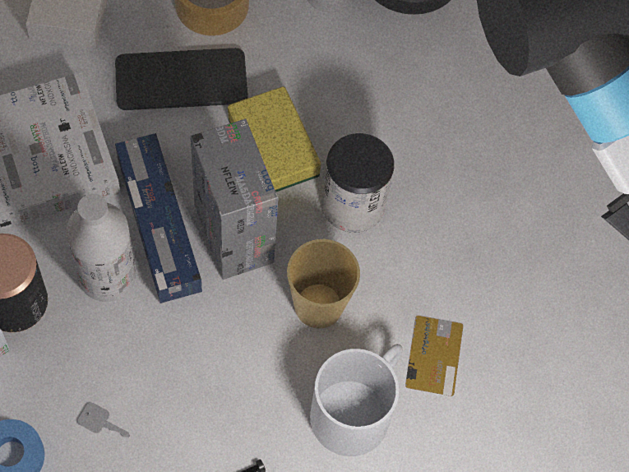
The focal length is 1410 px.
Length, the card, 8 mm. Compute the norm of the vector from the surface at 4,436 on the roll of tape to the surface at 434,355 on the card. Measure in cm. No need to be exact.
approx. 47 cm

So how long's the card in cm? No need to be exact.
That 8 mm doesn't fit this picture. I'd estimate 8 cm.

